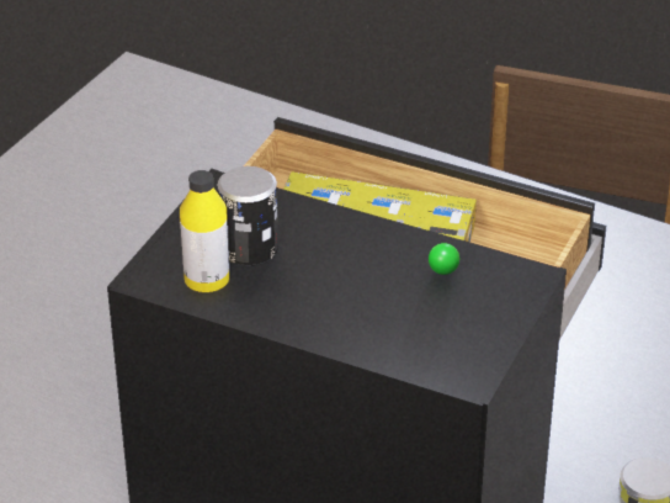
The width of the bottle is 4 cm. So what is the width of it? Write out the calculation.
Physical span ≈ 4.0 cm (as stated)
So the width is 4.0 cm.
